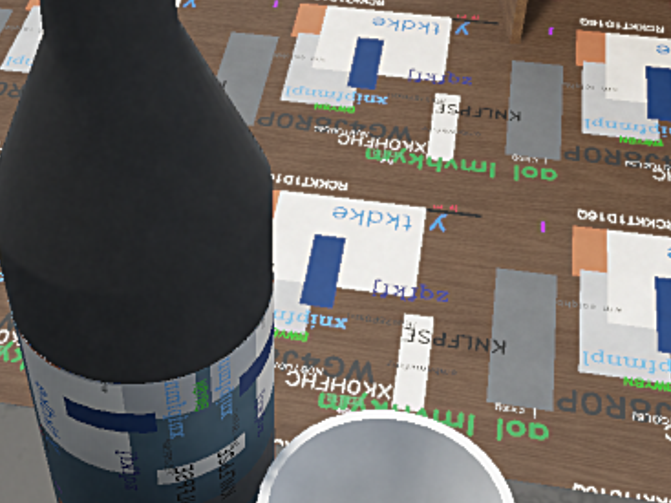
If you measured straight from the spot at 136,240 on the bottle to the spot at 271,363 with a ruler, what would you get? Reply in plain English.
The distance is about 88 mm.
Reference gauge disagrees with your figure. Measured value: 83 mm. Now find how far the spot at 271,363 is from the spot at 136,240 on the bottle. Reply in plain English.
83 mm
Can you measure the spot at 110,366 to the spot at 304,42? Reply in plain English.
Straight line: 1386 mm.
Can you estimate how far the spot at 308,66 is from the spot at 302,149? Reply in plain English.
It comes to 162 mm.
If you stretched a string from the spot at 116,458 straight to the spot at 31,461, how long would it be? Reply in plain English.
138 mm
